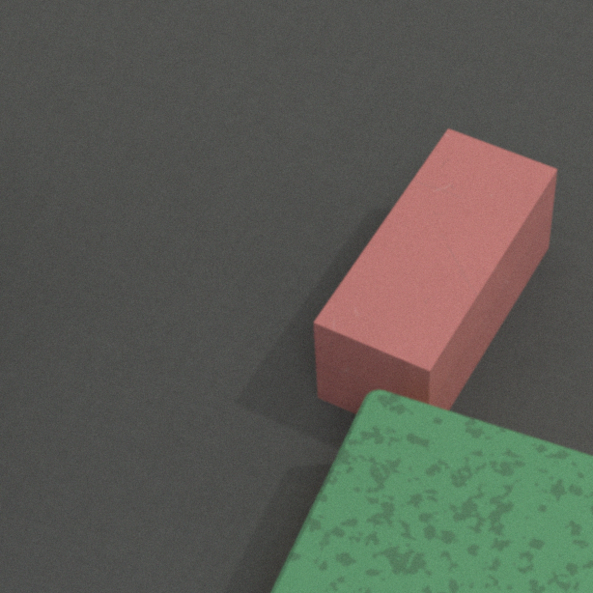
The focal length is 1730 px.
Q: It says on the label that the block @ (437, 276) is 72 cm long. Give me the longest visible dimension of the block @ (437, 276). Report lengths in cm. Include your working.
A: 72 cm can't be right, so I'll go by the picture.
Distance ~ 40.3 cm
Endpoints: (353, 412), (512, 152)
Apparent size = sqrt((512 - 353)**2 + (412 - 152)**2) = 305 px
Physical size = distance * apparent size / focal length = 40.3 * 305 / 1730 = 7.1 cm
